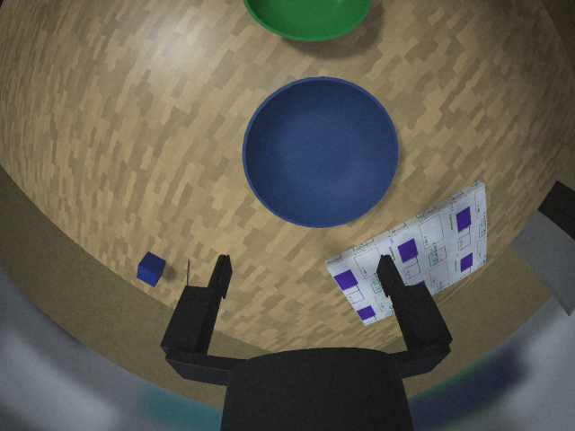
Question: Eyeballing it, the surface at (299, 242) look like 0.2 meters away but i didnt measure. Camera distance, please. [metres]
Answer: approx. 0.276 meters

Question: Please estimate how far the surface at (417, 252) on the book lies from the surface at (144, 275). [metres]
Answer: approx. 0.37 meters

